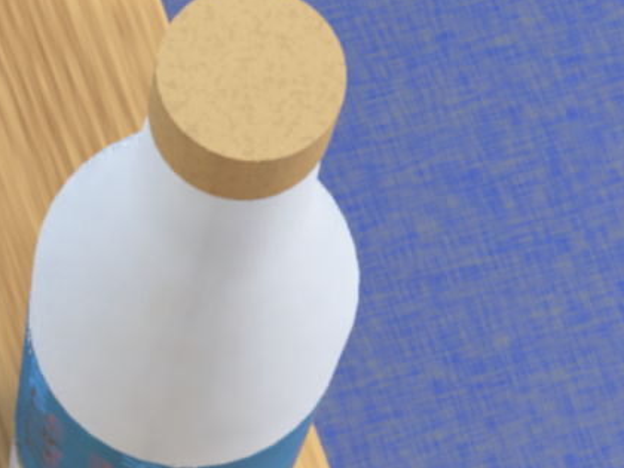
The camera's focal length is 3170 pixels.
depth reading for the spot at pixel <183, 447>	58 centimetres
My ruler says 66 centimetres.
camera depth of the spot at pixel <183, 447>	66 centimetres
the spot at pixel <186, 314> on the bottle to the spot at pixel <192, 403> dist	3 centimetres
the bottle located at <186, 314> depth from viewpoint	62 centimetres
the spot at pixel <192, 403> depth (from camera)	64 centimetres
